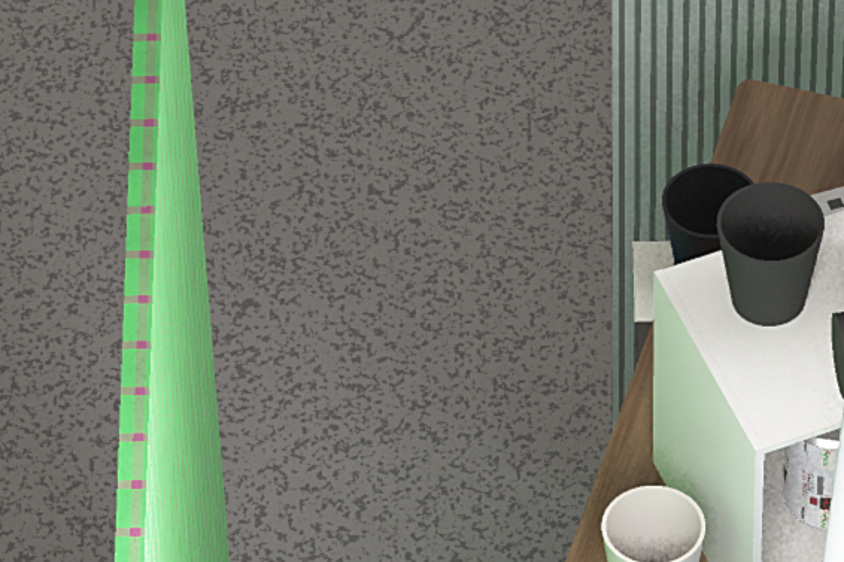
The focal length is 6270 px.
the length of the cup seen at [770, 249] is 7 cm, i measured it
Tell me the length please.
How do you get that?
True span = 7.0 cm, as given
Answer: 7.0 cm
